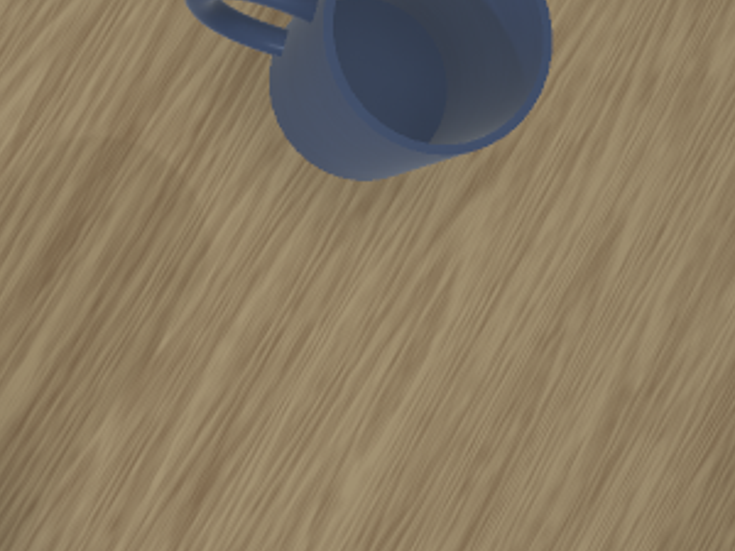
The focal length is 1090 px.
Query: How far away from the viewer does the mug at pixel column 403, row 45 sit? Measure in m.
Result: Looks like 0.409 meters.
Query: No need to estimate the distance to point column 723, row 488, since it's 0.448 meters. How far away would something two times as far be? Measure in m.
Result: It works out to 0.896 meters.
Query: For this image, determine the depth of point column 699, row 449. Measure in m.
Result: The depth is 0.445 meters.
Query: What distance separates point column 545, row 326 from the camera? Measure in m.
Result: 0.428 meters.
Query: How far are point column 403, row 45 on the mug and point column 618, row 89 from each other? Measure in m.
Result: It comes to 0.092 meters.
